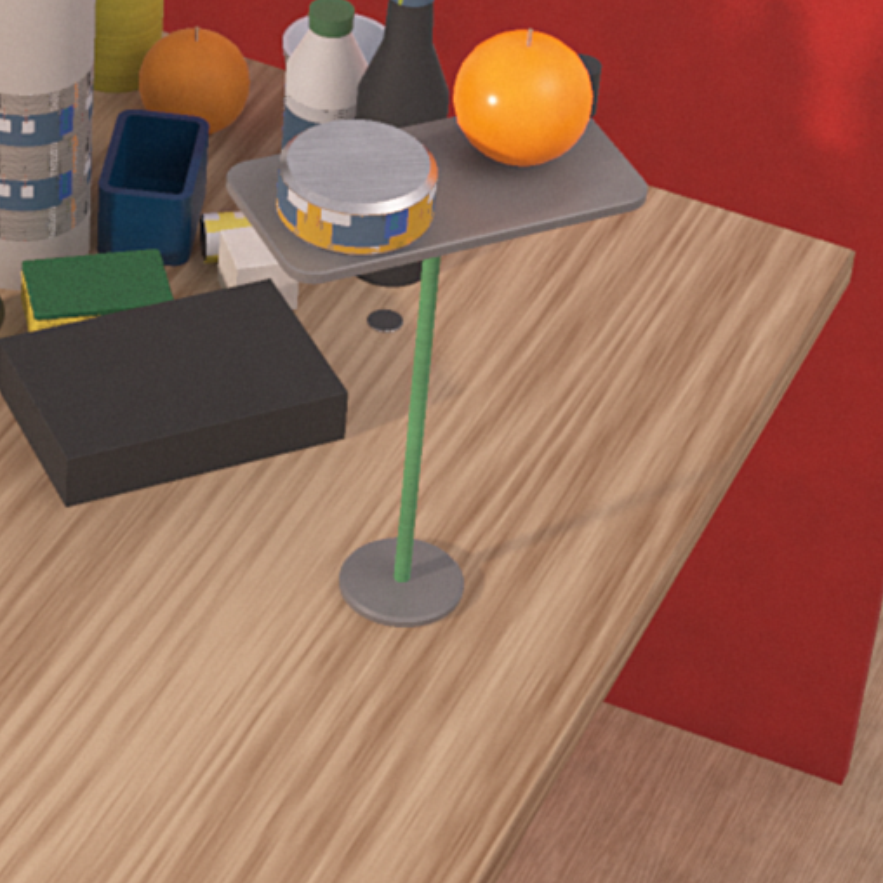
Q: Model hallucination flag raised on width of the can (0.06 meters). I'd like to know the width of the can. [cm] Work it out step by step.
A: Depth ≈ 193.4 cm
Opposite edges: (278, 187), (435, 187)
Size in the image = 435 - 278 = 157 px
Focal length ≈ 3630 px
True size = depth * size in the image / focal length = 193.4 * 157 / 3630 = 8.4 cm
